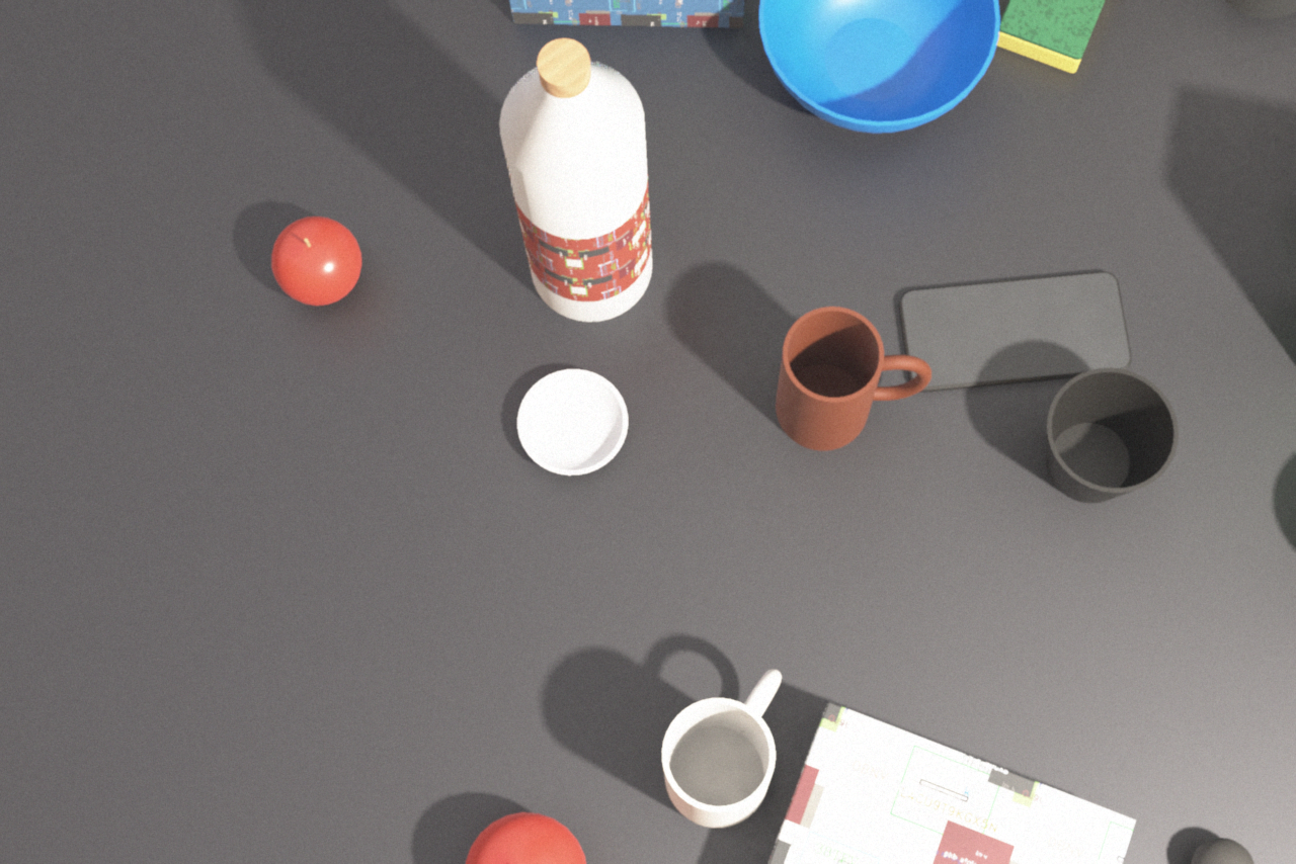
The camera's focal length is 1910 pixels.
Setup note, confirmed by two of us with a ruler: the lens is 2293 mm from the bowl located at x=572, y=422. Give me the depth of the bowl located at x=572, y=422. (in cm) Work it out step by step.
Distance ≈ 229.3 cm (as stated)
So the depth is 229.3 cm.
